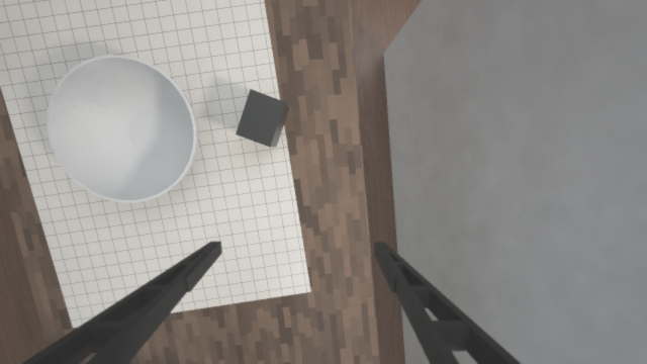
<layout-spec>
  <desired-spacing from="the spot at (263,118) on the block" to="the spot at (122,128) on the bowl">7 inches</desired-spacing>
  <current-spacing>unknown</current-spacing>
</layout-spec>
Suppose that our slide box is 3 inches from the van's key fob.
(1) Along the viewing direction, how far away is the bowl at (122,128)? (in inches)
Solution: roughly 14 inches
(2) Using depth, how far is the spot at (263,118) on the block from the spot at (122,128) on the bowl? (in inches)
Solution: roughly 8 inches
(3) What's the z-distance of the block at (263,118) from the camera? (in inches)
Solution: roughly 12 inches
